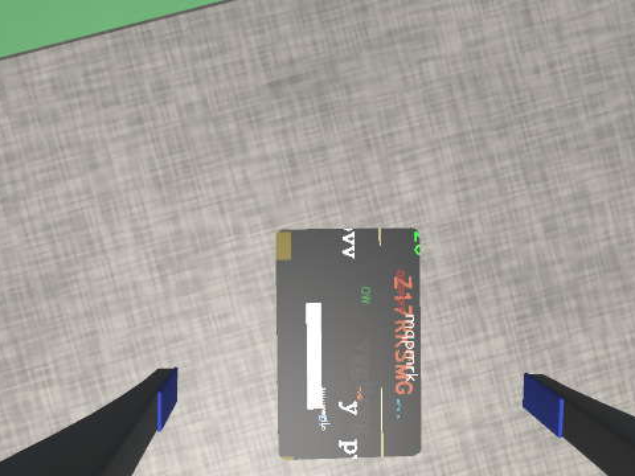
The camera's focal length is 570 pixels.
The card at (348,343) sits 21.2 centimeters from the camera.
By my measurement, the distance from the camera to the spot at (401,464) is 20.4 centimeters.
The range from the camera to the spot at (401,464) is 20.4 centimeters.
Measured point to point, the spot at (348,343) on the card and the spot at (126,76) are 12.1 centimeters apart.
